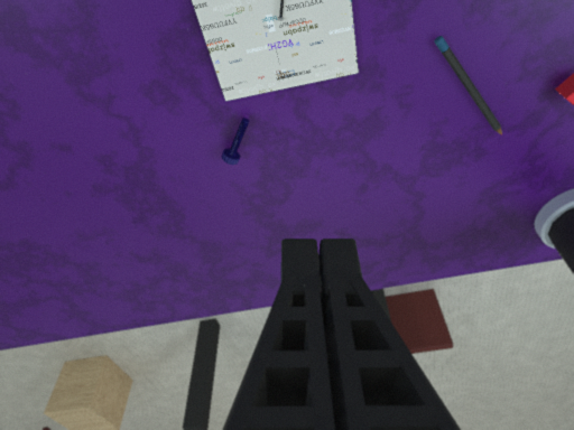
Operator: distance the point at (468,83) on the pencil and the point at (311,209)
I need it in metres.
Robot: approx. 0.216 m
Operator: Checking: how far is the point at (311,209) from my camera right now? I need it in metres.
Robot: approx. 0.498 m
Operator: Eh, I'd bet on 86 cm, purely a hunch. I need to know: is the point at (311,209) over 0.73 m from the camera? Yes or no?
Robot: no
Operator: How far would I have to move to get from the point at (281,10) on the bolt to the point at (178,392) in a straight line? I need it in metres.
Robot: approx. 2.624 m
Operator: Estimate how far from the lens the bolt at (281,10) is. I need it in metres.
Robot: approx. 0.335 m
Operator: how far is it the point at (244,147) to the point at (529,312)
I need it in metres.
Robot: approx. 2.095 m
